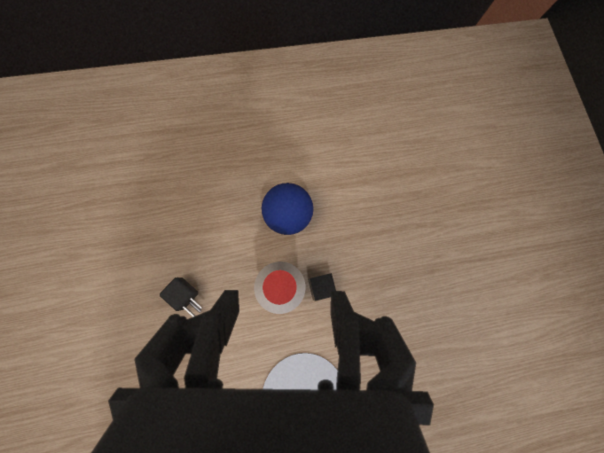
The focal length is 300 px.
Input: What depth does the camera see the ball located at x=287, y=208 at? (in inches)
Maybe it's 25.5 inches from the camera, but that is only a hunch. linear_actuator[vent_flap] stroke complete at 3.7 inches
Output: Along the camera's viewing axis, the ball located at x=287, y=208 is 13.6 inches out.
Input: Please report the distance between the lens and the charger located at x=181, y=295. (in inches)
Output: The camera is separated from the charger located at x=181, y=295 by 14 inches.
